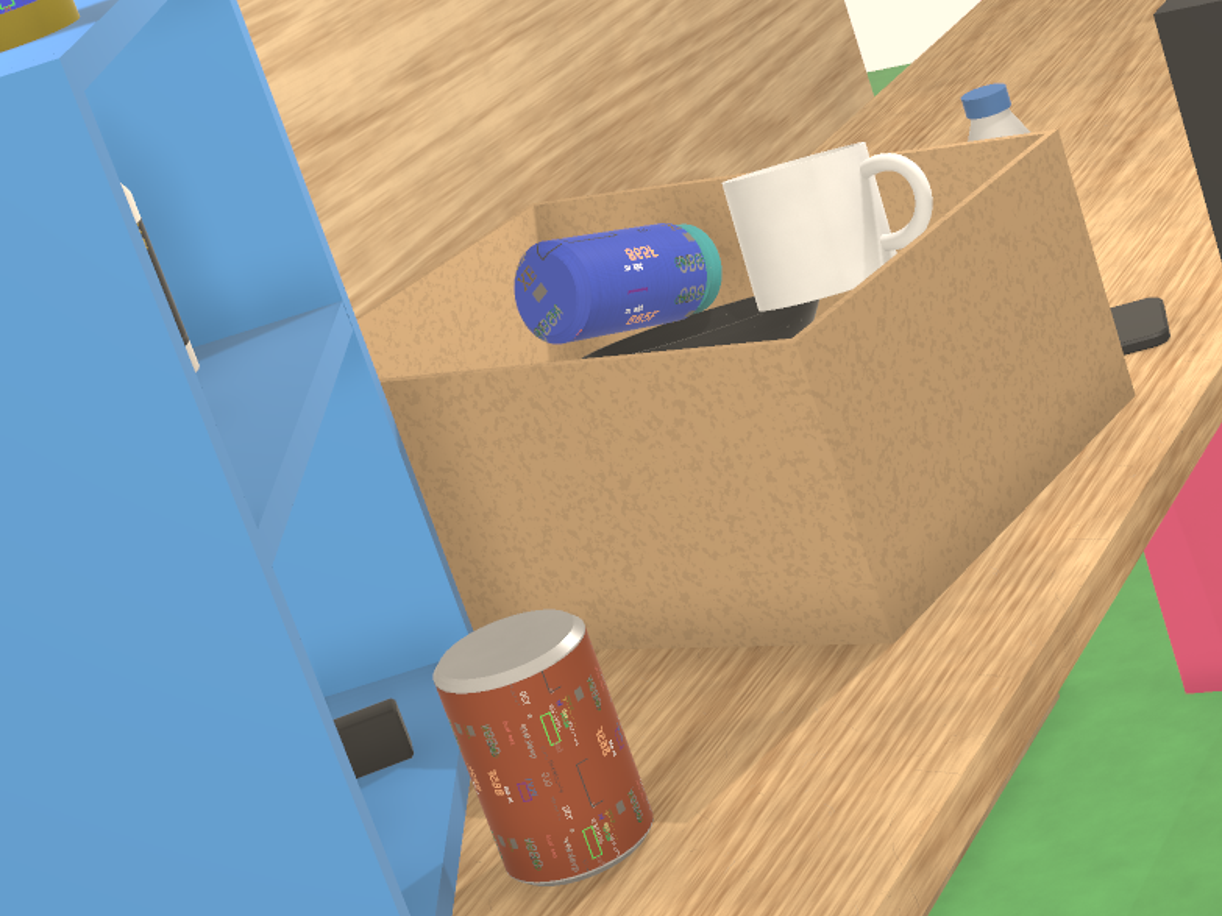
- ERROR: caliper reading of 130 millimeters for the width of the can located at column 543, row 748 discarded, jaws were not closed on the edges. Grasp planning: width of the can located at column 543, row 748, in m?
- Around 0.07m
